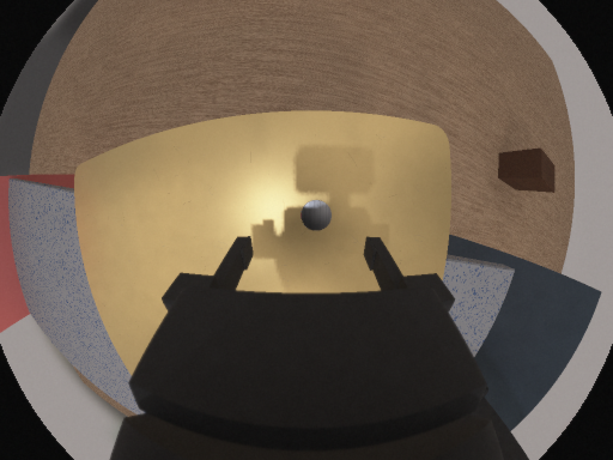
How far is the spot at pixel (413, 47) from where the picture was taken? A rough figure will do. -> Roughly 36 inches
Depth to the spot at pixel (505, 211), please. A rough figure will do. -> Roughly 45 inches
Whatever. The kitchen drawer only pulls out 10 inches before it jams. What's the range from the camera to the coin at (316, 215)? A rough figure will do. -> Roughly 6 inches
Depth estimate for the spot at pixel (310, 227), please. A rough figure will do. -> Roughly 6 inches
